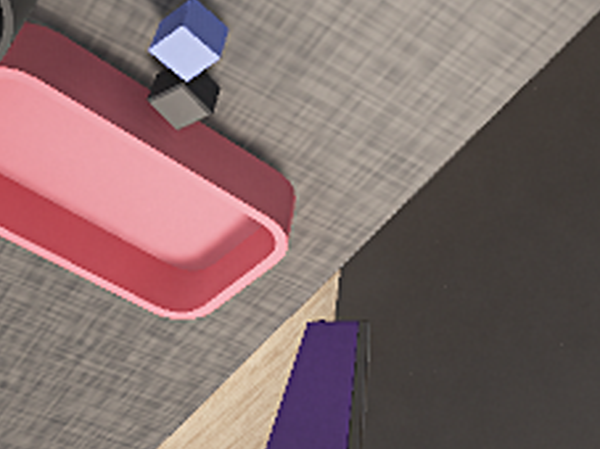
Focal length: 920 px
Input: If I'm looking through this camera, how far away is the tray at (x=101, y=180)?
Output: 20.2 inches
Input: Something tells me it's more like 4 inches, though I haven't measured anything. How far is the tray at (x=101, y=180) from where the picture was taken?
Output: 20.2 inches
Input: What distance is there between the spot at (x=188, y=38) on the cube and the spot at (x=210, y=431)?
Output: 65.5 inches
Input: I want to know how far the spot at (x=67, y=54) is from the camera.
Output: 17.4 inches
